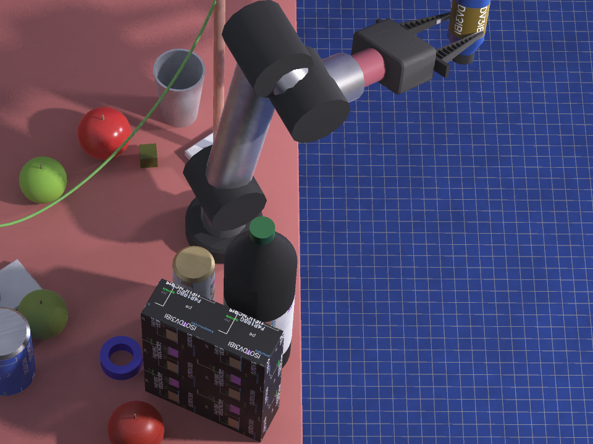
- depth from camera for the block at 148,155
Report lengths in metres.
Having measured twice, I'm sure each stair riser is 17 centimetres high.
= 2.82
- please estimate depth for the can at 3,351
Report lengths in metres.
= 2.57
